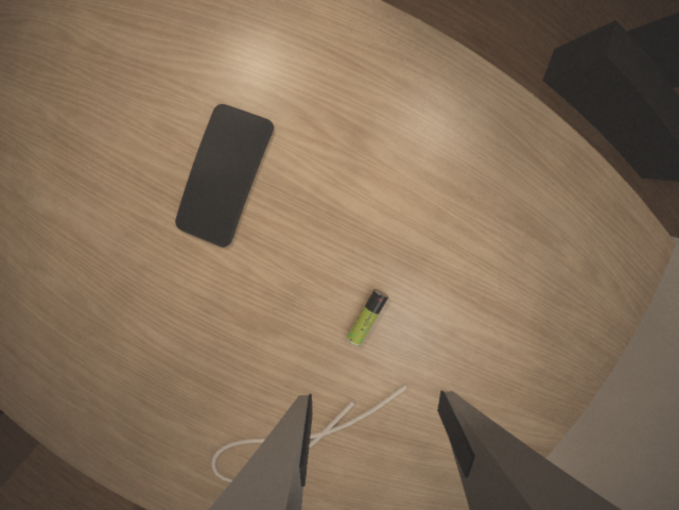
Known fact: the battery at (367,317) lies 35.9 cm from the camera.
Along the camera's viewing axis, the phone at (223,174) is 33 cm out.
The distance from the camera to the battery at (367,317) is 35.9 cm.
